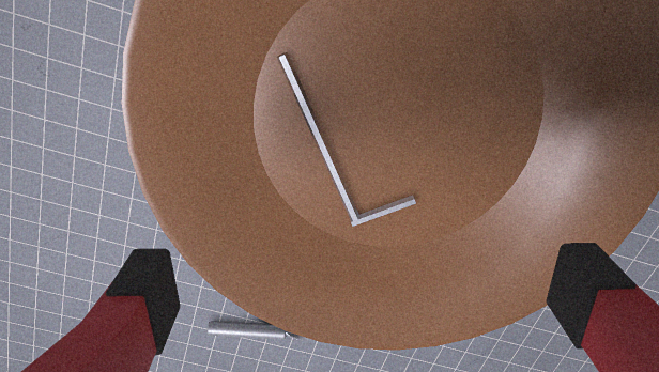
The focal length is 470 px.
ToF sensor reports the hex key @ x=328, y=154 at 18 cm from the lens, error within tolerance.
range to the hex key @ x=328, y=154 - 18 cm.
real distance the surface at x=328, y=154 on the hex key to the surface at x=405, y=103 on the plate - 3 cm.
